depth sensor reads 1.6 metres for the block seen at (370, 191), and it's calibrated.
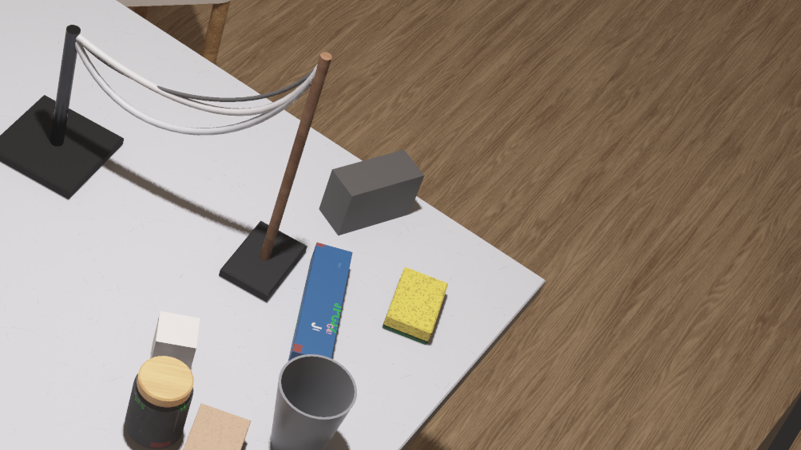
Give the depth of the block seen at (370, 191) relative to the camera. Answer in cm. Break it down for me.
Depth = 160.0 cm (given)
So the depth is 160.0 cm.
